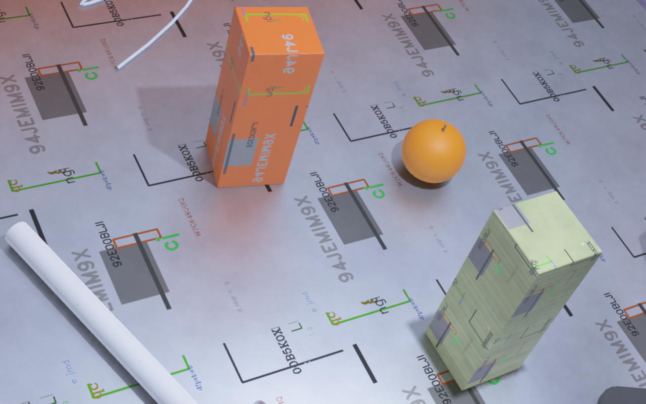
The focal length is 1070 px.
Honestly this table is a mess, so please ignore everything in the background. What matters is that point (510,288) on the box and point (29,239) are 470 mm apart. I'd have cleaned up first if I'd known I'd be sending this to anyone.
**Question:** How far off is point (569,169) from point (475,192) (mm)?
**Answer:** 143

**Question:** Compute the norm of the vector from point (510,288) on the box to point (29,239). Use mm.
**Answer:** 470

